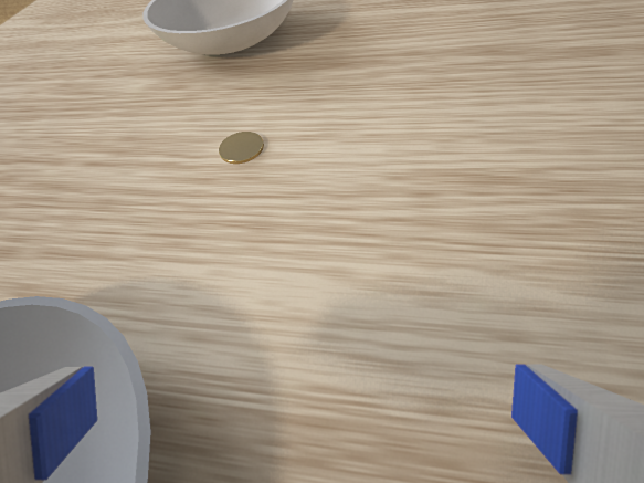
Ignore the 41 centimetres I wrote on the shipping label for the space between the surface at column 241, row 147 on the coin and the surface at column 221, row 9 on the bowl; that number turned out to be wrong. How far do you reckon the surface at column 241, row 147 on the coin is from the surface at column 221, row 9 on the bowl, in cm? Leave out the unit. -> 17.2
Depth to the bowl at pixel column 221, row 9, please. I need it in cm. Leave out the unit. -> 27.4
